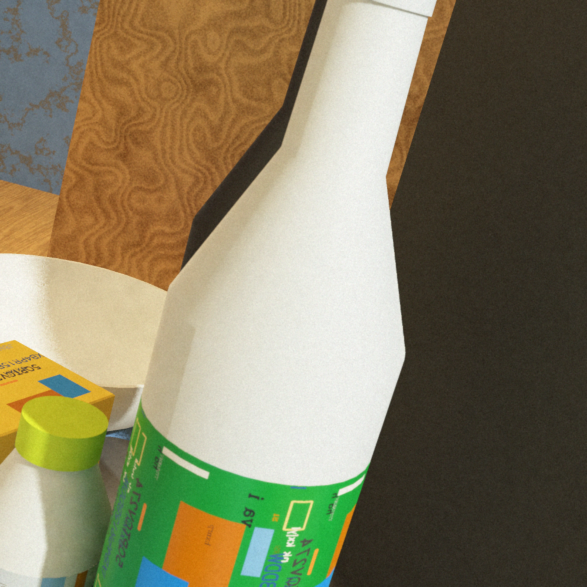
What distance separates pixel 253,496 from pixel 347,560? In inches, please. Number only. 10.1
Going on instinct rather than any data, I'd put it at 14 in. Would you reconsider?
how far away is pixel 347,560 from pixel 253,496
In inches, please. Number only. 10.1
